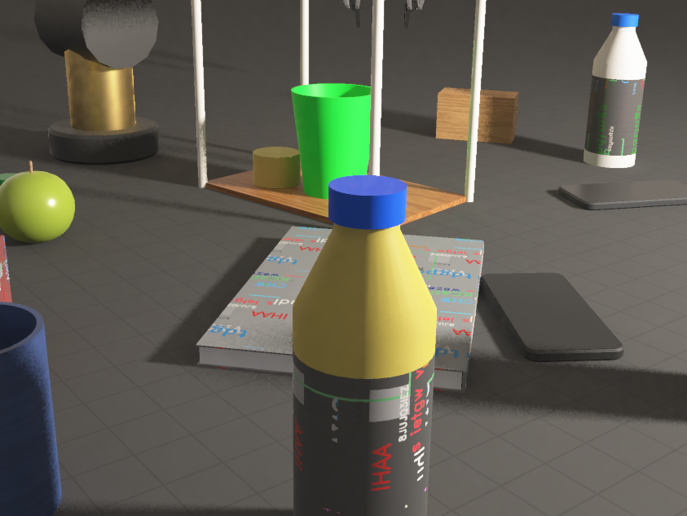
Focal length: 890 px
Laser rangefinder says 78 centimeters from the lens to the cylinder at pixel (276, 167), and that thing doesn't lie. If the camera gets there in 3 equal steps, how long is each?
26 centimeters

